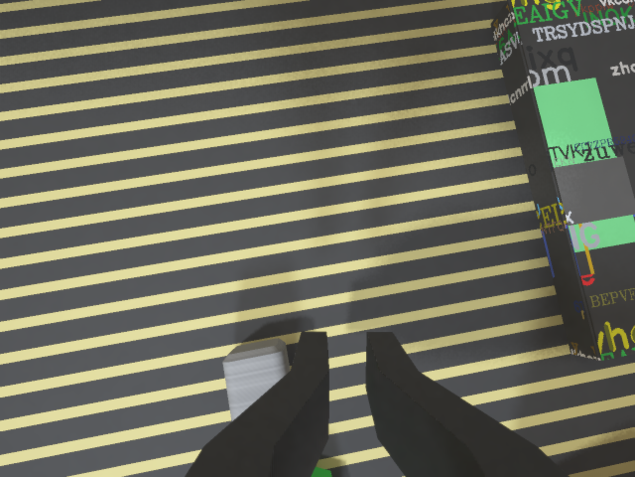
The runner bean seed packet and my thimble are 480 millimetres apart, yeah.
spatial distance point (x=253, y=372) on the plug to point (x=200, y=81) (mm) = 146
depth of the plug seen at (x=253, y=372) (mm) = 155
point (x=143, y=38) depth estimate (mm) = 202
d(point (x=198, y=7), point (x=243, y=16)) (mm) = 24
